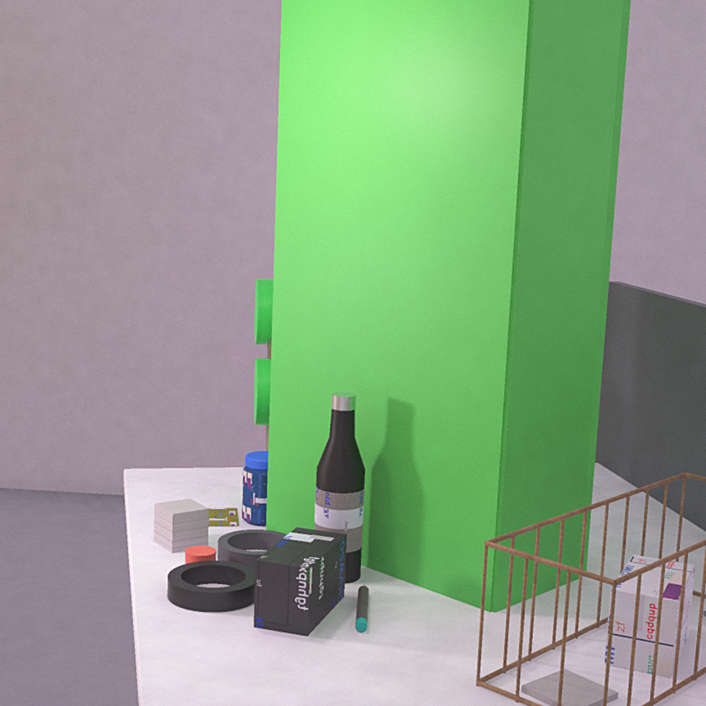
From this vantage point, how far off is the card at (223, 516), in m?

approx. 1.7 m

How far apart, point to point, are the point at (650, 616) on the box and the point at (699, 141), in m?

approx. 3.68 m

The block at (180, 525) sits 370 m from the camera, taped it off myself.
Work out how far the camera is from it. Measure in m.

It looks closer to 1.54 m, so I'd double-check that 370 m.

